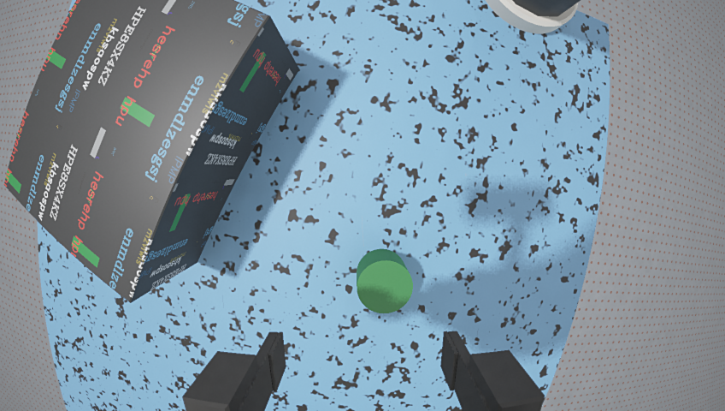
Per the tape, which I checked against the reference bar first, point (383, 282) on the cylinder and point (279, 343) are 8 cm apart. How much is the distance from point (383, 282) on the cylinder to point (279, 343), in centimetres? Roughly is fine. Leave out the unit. 8
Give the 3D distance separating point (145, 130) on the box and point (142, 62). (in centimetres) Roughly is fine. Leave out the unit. 3
